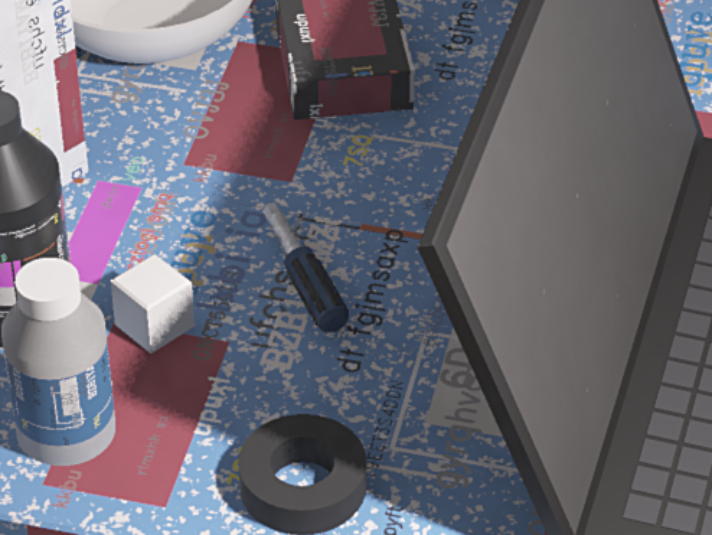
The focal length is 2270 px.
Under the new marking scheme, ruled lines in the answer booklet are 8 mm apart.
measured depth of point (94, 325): 1100 mm
